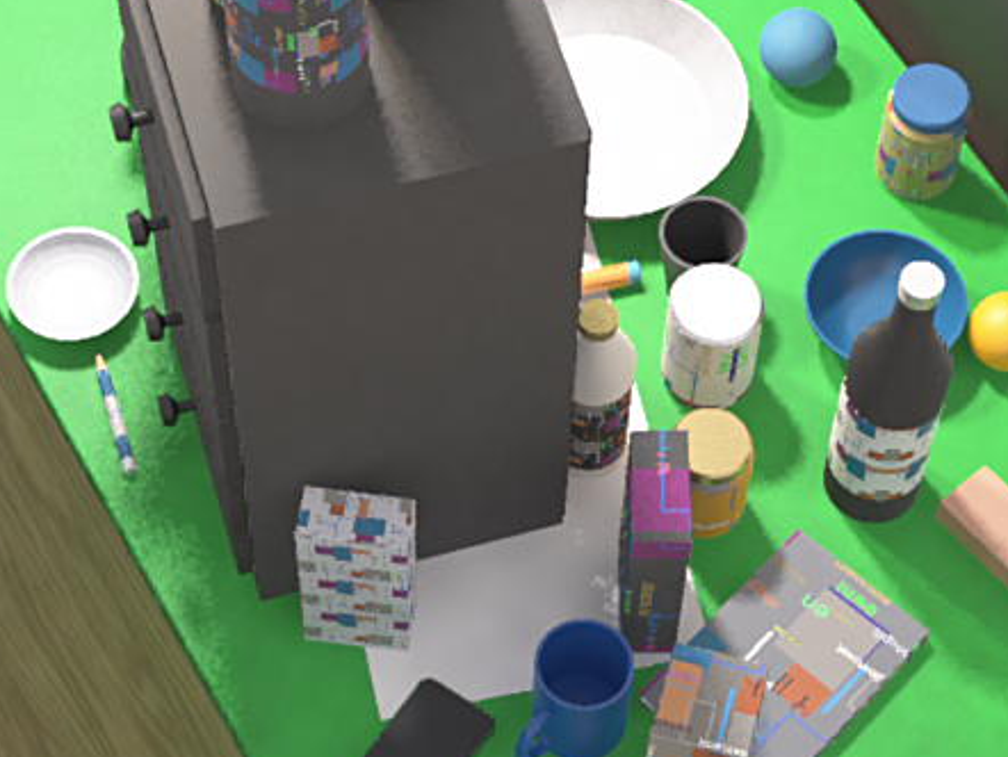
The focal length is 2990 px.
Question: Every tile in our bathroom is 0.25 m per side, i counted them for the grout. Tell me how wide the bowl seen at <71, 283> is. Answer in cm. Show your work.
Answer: Distance from the camera ≈ 243.5 cm
Edges: (7, 283), (135, 283)
Span in the image = 135 - 7 = 128 px
Real span = distance from the camera * span in the image / focal length = 243.5 * 128 / 2990 = 10.4 cm
